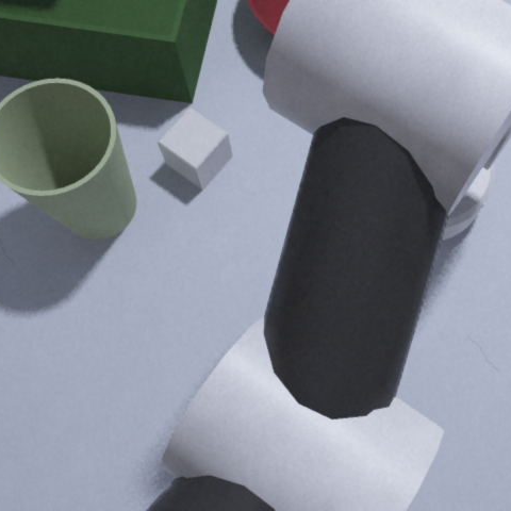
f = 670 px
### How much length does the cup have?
Around 10.5 centimetres.

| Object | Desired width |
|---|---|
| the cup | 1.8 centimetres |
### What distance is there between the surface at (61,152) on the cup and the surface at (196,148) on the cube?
Around 9.1 centimetres.

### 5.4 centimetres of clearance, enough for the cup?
No.

